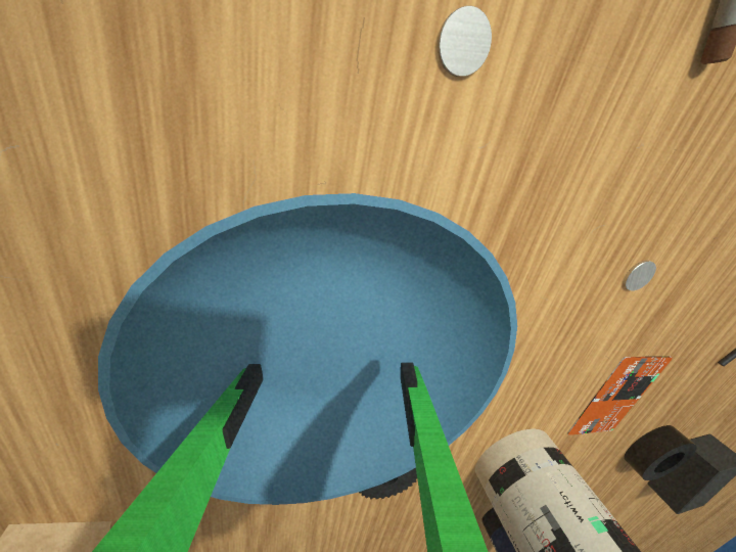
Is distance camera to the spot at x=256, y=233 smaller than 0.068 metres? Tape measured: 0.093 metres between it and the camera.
No.

